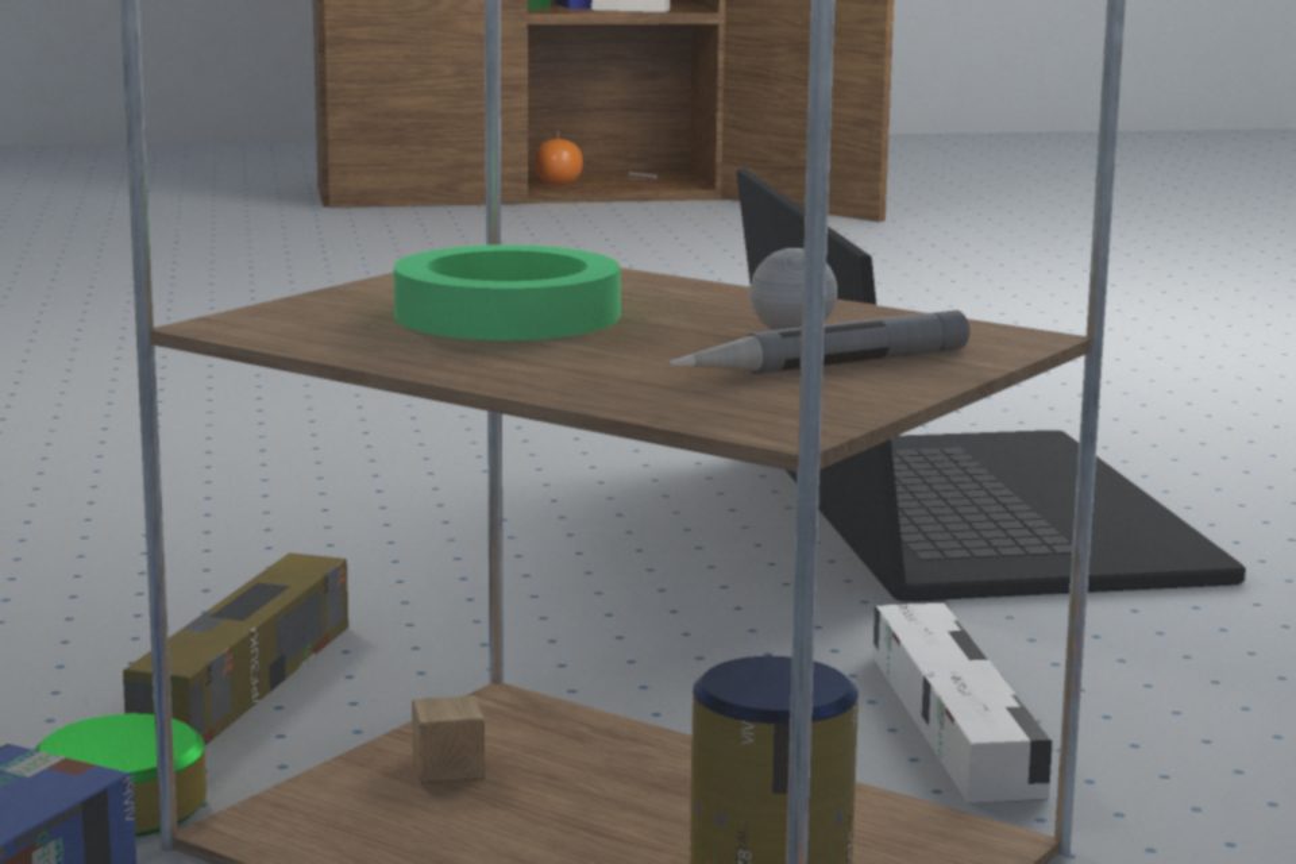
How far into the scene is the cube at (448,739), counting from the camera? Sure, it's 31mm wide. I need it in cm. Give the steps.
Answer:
Real size = 3.1 cm (your figure)
Opposite edges: (412, 741), (483, 737)
Apparent size = √((483 − 412)² + (741 − 737)²) = 71 px
Focal length ≈ 2290 px
Depth = focal length × real size ÷ apparent size = 2290 × 3.1 ÷ 71 = 100.0 cm
